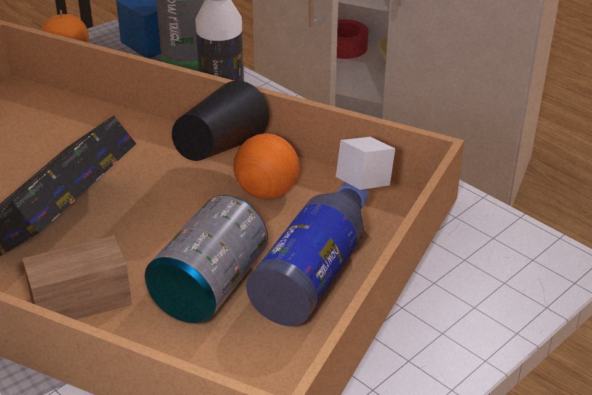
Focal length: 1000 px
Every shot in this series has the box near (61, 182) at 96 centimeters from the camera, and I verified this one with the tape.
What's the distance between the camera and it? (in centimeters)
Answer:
96
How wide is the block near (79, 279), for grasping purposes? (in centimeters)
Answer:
8.8
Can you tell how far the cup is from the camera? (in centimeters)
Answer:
100.1
